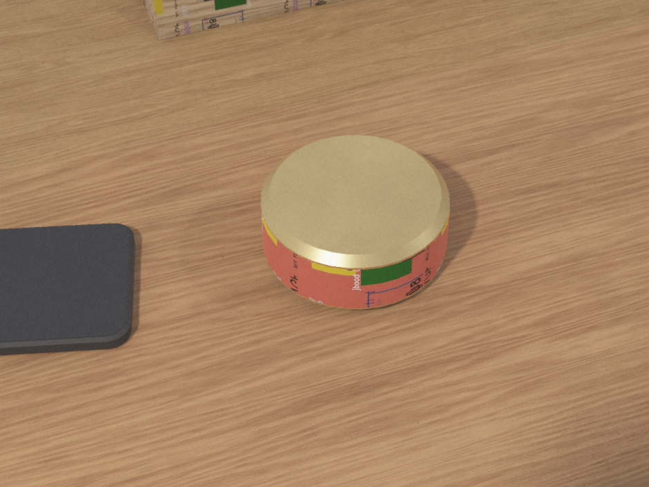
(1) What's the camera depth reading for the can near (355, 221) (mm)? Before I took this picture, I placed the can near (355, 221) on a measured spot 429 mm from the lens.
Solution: 429 mm.
